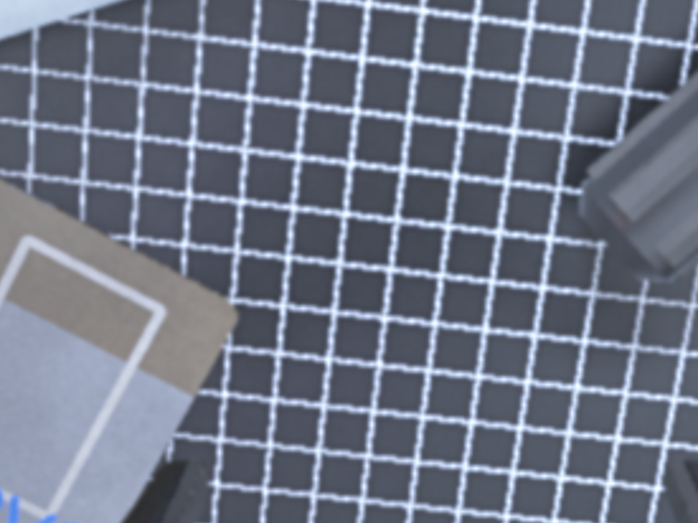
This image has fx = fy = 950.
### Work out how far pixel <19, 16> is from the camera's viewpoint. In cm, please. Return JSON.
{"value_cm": 13.2}

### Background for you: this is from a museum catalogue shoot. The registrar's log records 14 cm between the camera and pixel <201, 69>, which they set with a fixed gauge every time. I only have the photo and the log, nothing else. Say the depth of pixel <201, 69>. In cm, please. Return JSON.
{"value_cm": 14}

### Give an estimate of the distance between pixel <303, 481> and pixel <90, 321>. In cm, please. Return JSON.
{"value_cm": 4.2}

